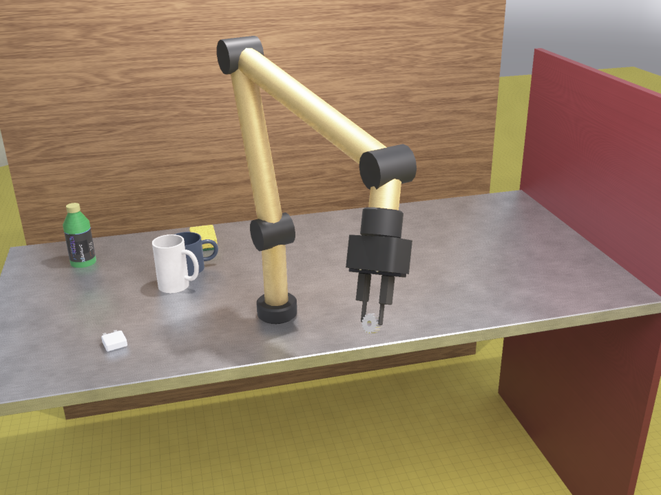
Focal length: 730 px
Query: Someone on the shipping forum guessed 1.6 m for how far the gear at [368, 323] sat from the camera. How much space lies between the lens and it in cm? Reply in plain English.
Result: It's roughly 117.6 centimetres from the lens.
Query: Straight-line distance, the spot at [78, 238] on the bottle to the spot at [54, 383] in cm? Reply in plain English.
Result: Straight line: 47.1 centimetres.
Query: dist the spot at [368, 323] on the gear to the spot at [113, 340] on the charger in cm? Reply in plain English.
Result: Around 54.7 centimetres.
